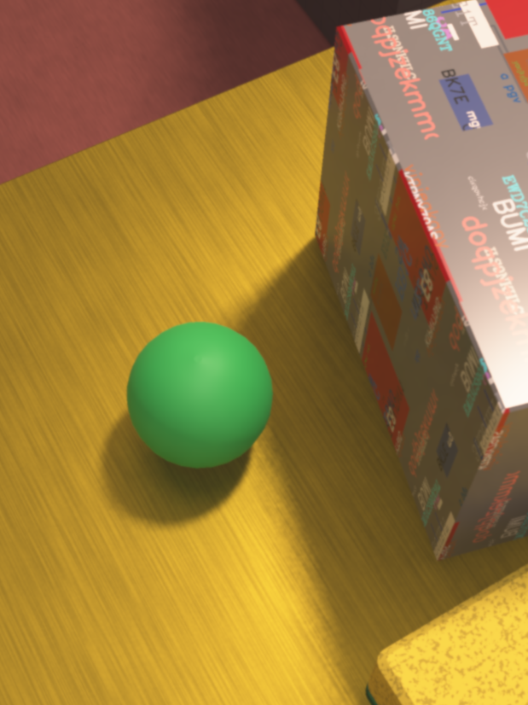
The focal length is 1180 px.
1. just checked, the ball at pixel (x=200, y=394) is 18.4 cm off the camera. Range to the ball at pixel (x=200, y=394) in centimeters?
18.4 cm
